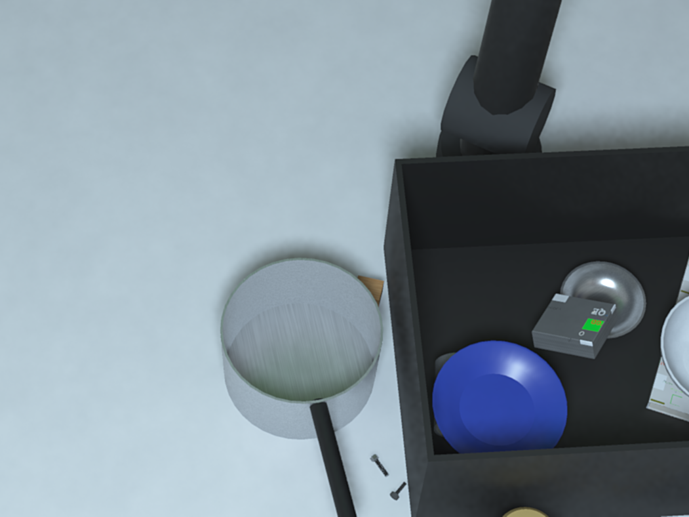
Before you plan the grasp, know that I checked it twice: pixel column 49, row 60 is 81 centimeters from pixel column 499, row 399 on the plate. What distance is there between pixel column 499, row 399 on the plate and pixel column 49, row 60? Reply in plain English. Straight-line distance, pixel column 499, row 399 on the plate to pixel column 49, row 60: 81 centimeters.
